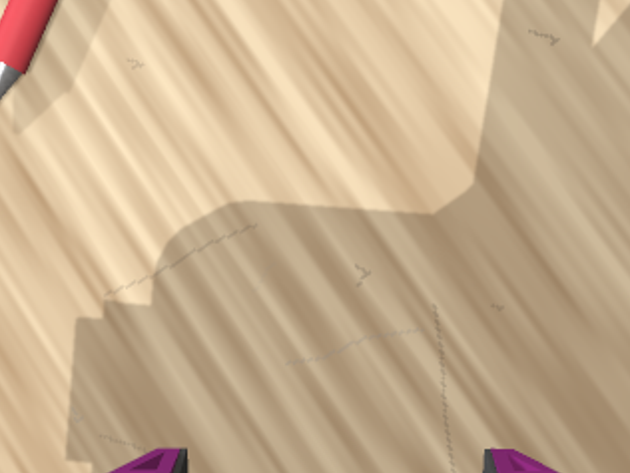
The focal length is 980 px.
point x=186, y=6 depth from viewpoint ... 18.2 cm
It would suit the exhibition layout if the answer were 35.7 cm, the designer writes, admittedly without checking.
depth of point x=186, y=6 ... 18.2 cm
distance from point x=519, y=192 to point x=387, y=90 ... 2.9 cm
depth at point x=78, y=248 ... 18 cm
